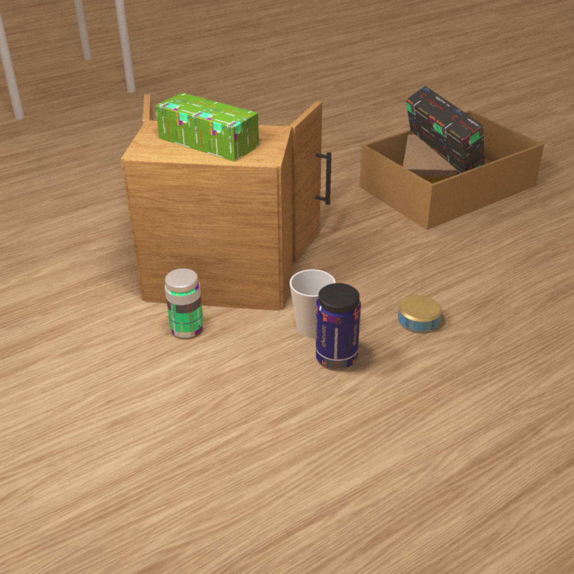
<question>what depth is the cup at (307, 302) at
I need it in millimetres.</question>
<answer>Looks like 1425 millimeters.</answer>
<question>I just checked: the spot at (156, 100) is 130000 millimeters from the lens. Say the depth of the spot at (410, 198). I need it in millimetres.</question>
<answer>It's roughly 1818 millimeters from the lens.</answer>
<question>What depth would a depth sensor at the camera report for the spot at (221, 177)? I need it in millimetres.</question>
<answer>It's about 1390 millimeters away.</answer>
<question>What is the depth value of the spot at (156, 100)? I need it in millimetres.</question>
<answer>I think there's been a mix-up: it looks like 2464 millimeters, not 130000 millimeters.</answer>
